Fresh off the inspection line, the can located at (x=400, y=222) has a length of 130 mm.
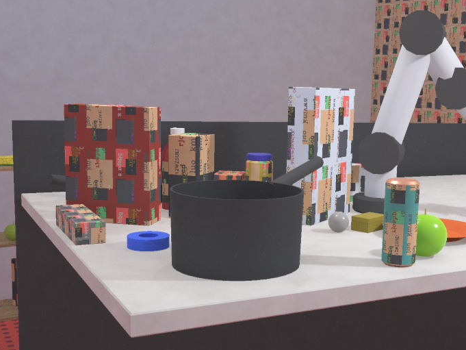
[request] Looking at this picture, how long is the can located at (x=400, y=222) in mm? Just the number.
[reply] 130
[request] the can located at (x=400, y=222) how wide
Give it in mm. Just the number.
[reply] 48
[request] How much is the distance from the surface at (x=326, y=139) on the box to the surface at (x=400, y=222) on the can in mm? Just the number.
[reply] 359
